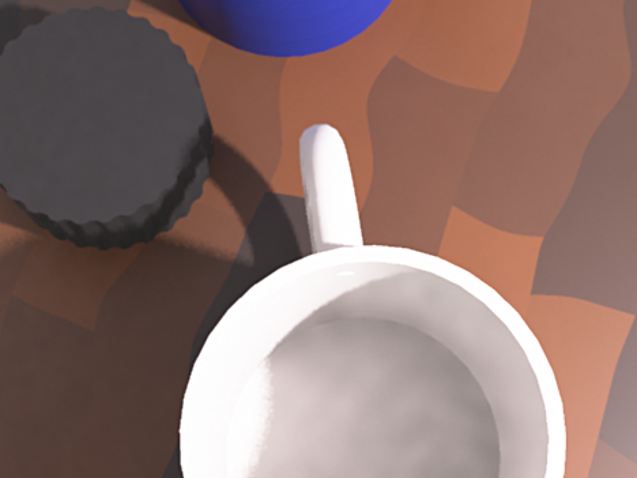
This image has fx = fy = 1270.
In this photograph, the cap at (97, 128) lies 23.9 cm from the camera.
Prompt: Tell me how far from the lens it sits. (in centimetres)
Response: 23.9 cm.

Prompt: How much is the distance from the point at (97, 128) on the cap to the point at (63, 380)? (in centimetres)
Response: 5.2 cm.

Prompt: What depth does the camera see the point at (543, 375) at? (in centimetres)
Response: 19.2 cm.

